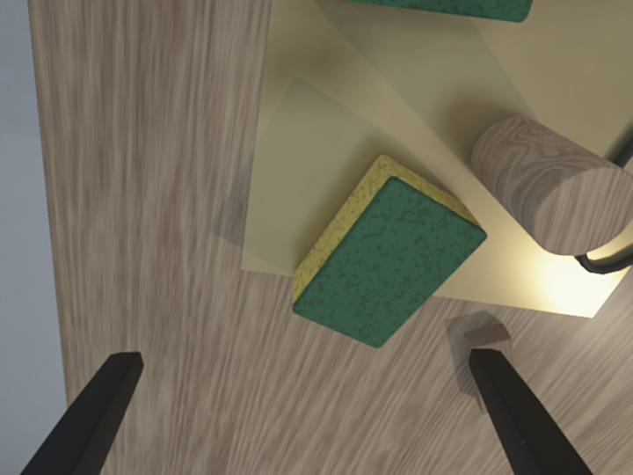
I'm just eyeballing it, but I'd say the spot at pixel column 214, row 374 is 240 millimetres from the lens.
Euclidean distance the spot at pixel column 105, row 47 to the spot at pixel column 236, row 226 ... 114 millimetres
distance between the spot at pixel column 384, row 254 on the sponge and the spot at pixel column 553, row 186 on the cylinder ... 87 millimetres
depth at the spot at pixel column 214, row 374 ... 318 millimetres
